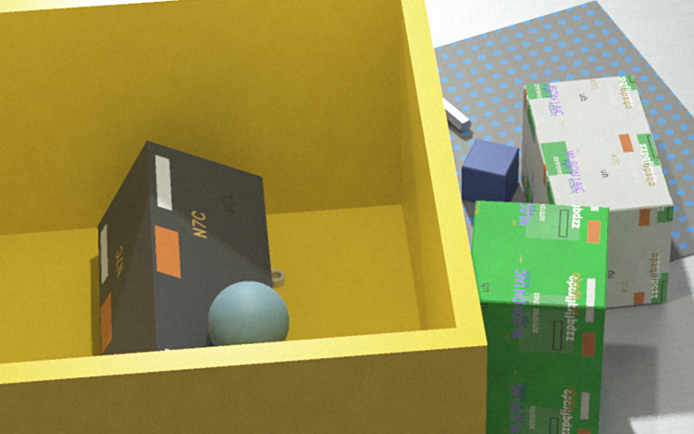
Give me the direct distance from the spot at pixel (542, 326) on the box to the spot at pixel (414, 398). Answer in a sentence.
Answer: In the real scene, the spot at pixel (542, 326) on the box and the spot at pixel (414, 398) are separated by 0.11 metres, point to point.
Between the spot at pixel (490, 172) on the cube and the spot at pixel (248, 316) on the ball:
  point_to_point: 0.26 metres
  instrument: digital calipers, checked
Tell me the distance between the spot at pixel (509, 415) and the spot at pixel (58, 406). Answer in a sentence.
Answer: The segment joining the spot at pixel (509, 415) and the spot at pixel (58, 406) has a length of 0.27 metres.
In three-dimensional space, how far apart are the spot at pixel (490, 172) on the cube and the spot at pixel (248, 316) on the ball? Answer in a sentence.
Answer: The segment joining the spot at pixel (490, 172) on the cube and the spot at pixel (248, 316) on the ball has a length of 0.26 metres.
